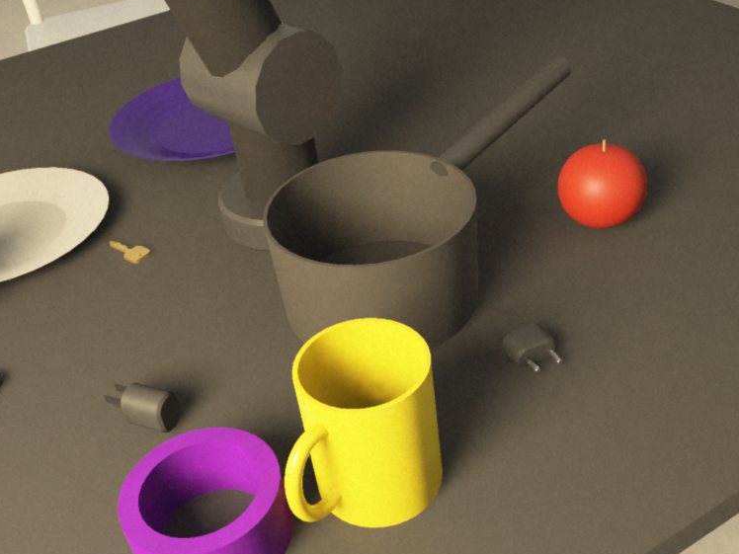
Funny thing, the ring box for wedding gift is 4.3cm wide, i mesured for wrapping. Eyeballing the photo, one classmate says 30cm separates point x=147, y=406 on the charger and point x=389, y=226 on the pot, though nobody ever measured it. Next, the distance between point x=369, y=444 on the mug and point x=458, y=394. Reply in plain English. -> Measured point to point, point x=369, y=444 on the mug and point x=458, y=394 are 15cm apart.
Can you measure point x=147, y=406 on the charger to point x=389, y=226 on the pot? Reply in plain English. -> The segment joining point x=147, y=406 on the charger and point x=389, y=226 on the pot has a length of 28.3cm.
